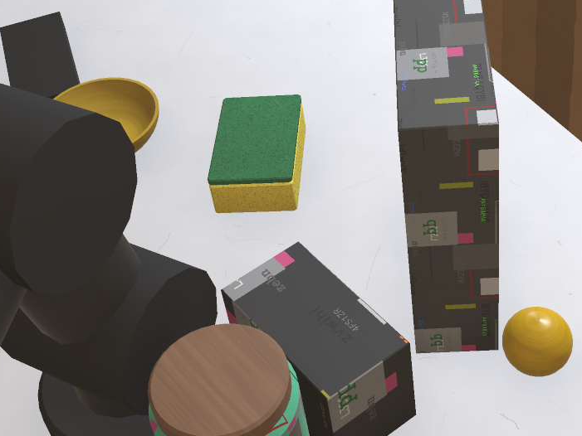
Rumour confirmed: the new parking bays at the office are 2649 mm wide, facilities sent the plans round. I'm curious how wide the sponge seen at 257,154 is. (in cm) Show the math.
Distance ≈ 90.9 cm
Edge pixels: (212, 153), (302, 153)
Size in pixels = 302 − 212 = 90 px
Focal length ≈ 1090 px
Real size = distance × size in pixels ÷ focal length = 90.9 × 90 ÷ 1090 = 7.5 cm
